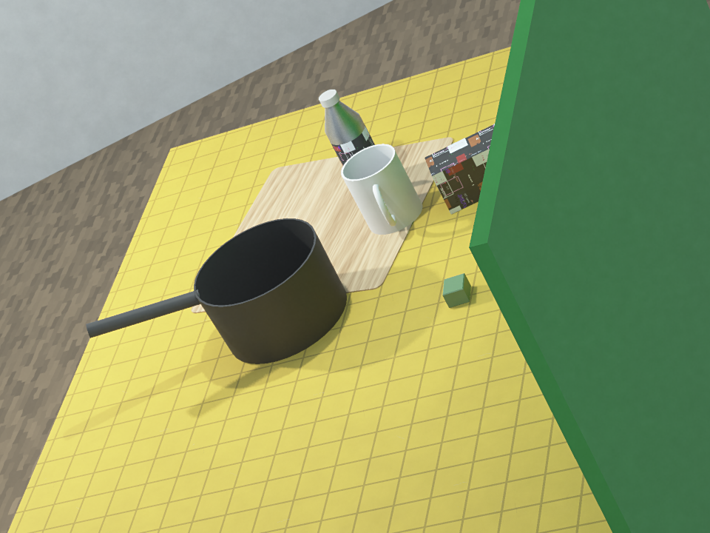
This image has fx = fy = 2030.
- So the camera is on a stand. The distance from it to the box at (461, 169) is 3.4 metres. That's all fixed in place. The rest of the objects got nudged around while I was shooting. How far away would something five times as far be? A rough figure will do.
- 17 metres.
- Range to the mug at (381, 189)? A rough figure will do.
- Approx. 3.4 metres.
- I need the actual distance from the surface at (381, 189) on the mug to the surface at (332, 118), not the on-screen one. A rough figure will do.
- Approx. 0.2 metres.
